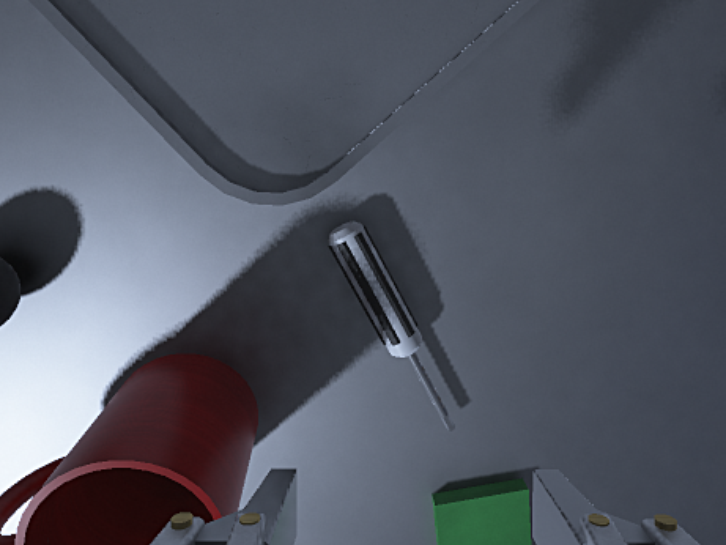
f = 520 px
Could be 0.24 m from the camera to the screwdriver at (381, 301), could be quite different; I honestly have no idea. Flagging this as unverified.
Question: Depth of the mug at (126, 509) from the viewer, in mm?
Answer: 257

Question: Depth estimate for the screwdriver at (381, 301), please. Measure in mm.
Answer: 254

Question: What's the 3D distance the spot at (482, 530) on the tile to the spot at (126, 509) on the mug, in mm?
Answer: 192

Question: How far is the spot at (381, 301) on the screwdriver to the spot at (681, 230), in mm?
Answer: 170

